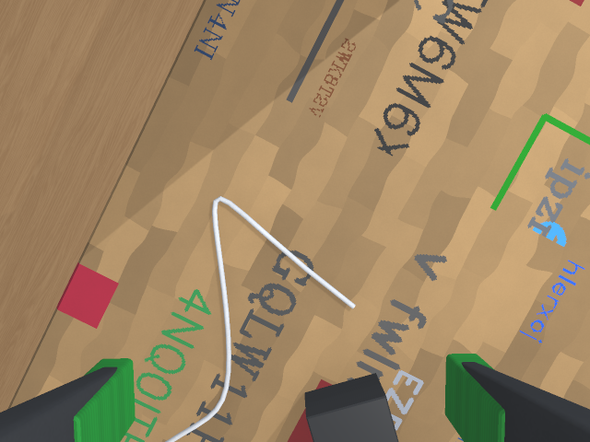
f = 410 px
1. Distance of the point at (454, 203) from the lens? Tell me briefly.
That's 238 mm.
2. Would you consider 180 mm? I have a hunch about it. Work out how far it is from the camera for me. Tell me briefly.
Close to 238 mm.
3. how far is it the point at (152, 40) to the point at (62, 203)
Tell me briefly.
That's roughly 423 mm.
